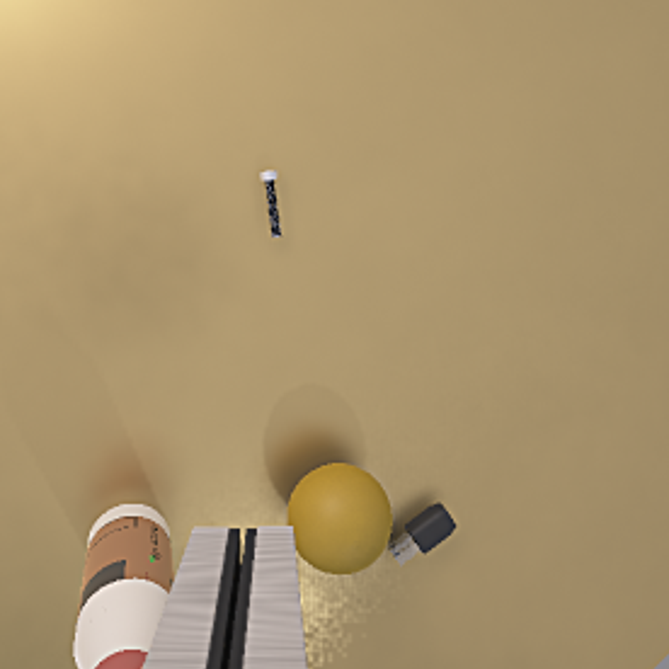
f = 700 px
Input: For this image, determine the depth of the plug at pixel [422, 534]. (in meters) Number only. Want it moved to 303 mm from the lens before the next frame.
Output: 0.422
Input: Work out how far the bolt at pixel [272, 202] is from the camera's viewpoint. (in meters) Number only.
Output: 0.366
